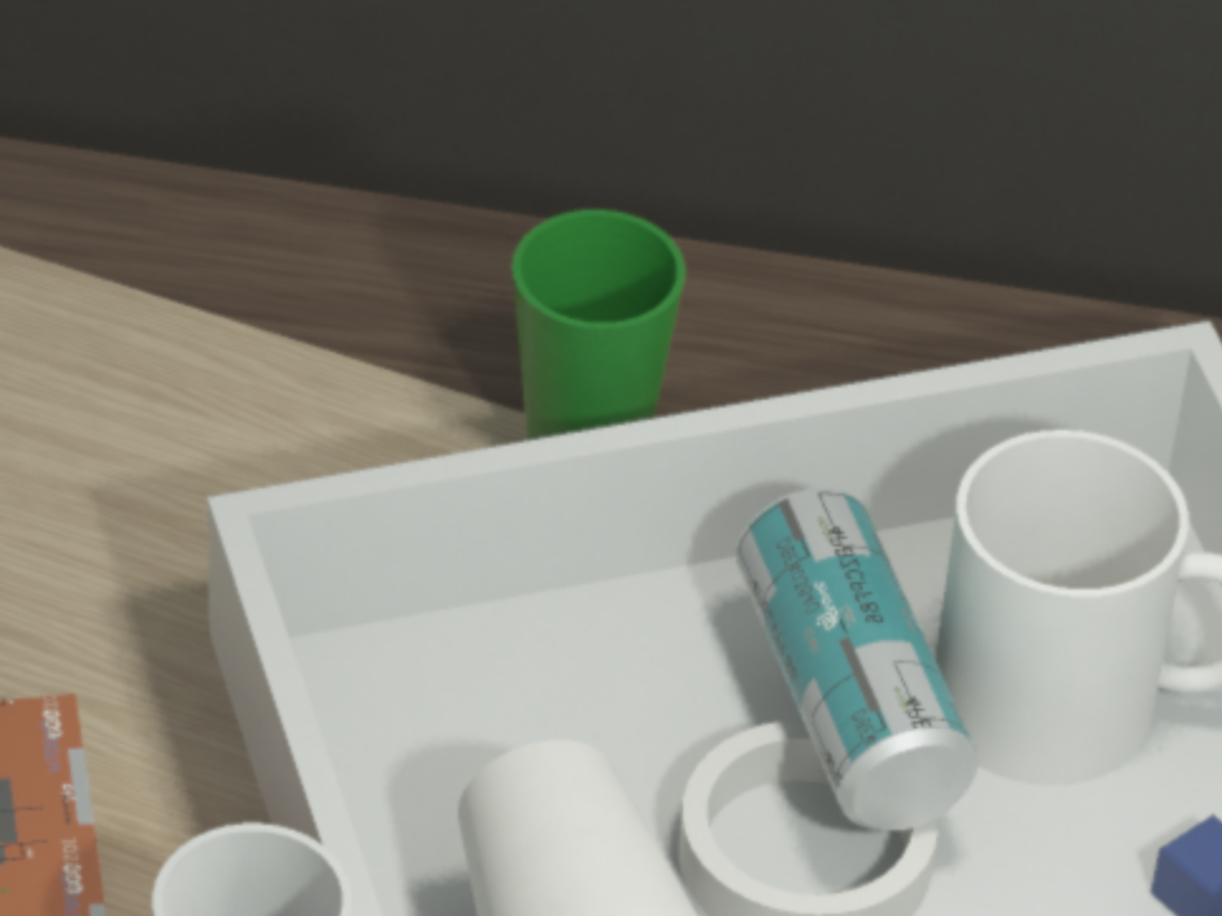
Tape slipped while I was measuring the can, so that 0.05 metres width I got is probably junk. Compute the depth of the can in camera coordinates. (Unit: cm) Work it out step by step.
Physical span ≈ 5.2 cm
Opposite edges: (790, 689), (919, 630)
Span in pixels = sqrt((919 - 790)^2 + (689 - 630)^2) = 142 px
Focal length ≈ 5150 px
Distance = focal length * physical span / span in pixels = 5150 * 5.2 / 142 = 188.6 cm
